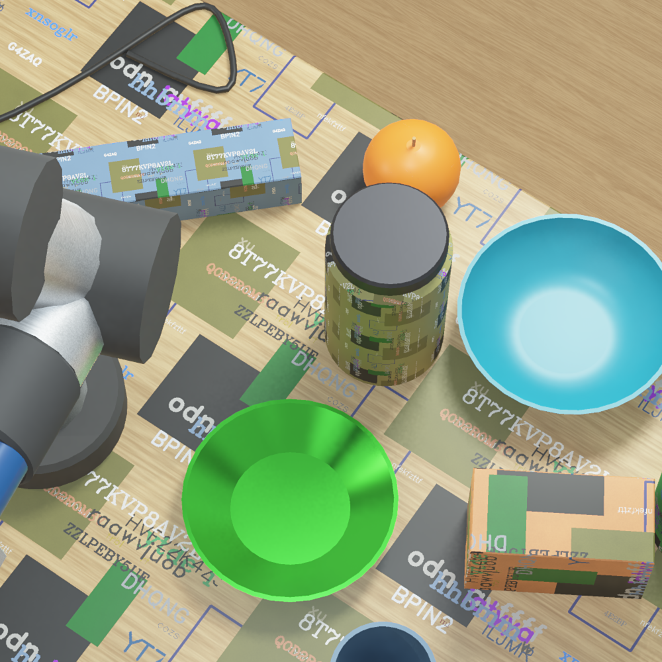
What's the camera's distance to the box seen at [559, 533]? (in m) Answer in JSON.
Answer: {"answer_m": 1.52}
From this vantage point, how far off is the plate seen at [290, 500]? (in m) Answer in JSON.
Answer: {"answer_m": 1.6}
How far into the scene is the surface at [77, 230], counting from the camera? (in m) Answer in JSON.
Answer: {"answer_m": 1.35}
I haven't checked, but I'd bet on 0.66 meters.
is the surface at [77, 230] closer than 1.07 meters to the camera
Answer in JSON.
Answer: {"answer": false}
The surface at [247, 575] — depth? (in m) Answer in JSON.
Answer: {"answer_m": 1.56}
